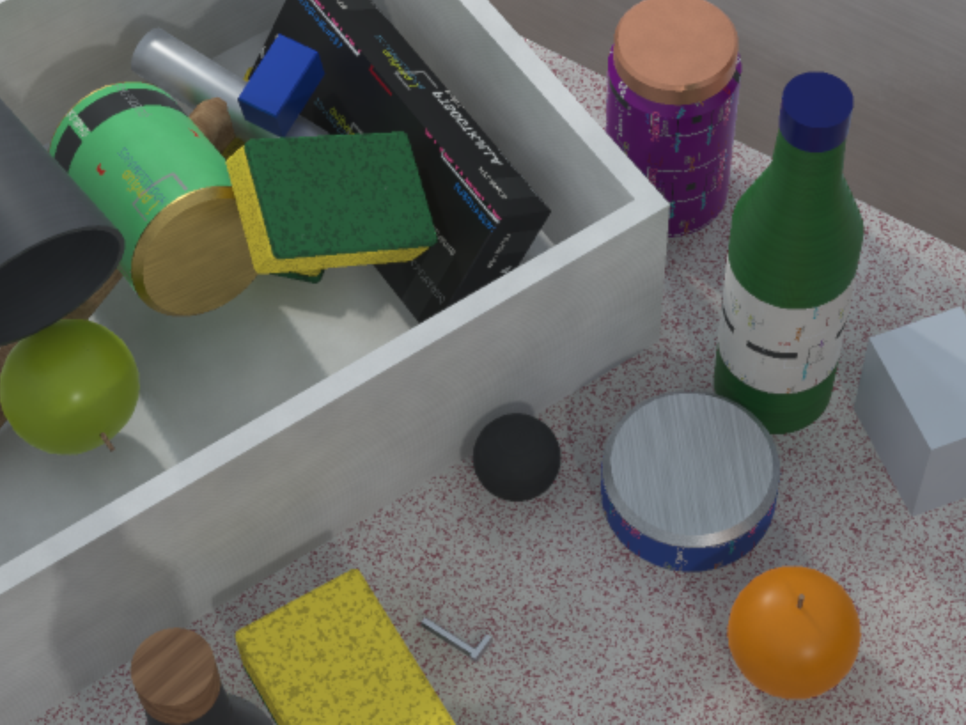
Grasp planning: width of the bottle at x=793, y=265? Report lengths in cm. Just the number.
5.9
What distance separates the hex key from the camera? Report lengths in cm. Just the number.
105.6
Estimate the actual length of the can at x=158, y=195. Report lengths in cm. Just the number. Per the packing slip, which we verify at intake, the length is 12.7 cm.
12.7
